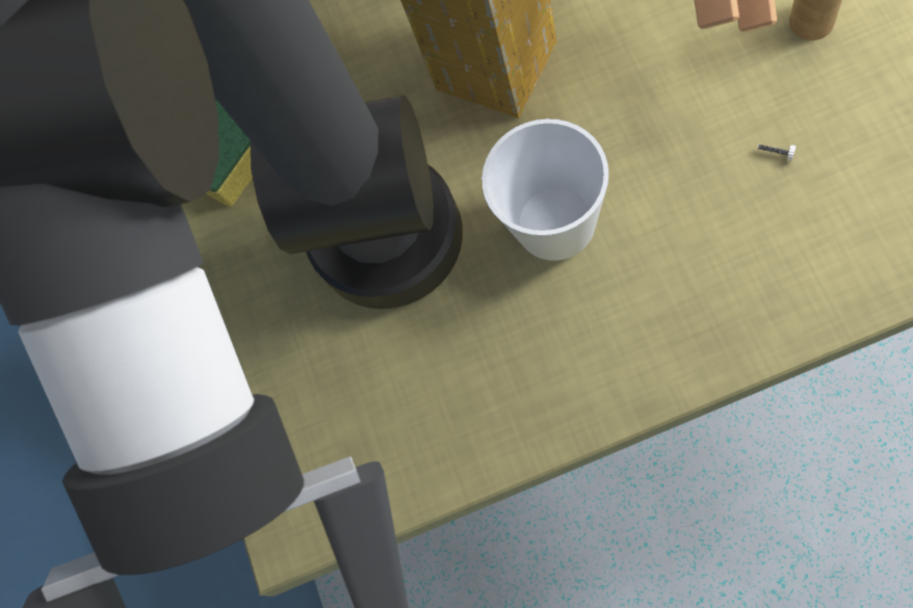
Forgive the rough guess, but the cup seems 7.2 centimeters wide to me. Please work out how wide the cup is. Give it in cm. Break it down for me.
Distance from the camera ≈ 64.7 cm
Edge pixels: (484, 170), (601, 203)
Apparent span = √((601 − 484)² + (203 − 170)²) = 122 px
Focal length ≈ 940 px
Physical span = distance from the camera × apparent span / focal length = 64.7 × 122 / 940 = 8.4 cm
